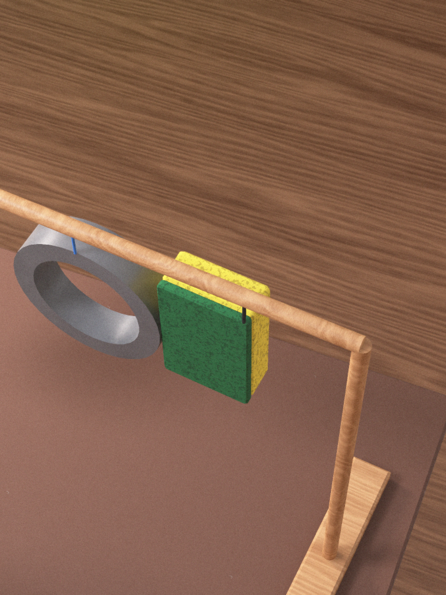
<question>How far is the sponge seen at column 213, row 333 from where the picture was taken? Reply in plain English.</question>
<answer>The distance from the camera to the sponge seen at column 213, row 333 is 73.7cm.</answer>
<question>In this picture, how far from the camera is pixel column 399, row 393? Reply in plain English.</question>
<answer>Along the camera's viewing axis, pixel column 399, row 393 is 99cm out.</answer>
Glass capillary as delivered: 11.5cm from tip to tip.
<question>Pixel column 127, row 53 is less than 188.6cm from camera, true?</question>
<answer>No.</answer>
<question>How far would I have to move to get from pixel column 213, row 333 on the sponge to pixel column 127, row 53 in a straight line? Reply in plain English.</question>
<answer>As the crow flies, pixel column 213, row 333 on the sponge to pixel column 127, row 53 is 166.9cm.</answer>
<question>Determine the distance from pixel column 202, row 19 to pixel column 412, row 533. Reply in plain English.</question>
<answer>The 3D distance between pixel column 202, row 19 and pixel column 412, row 533 comes to 108.5cm.</answer>
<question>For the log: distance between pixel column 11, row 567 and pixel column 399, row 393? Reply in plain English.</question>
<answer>From pixel column 11, row 567 to pixel column 399, row 393 it is 32.4cm.</answer>
